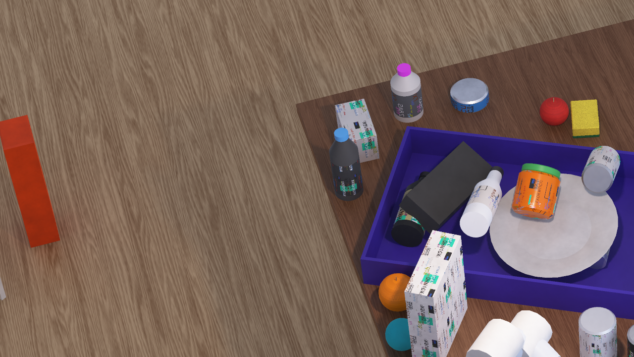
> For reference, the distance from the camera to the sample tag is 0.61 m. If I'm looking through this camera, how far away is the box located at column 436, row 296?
Depth: 4.58 m.
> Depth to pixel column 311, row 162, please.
Somewhere near 6.26 m.
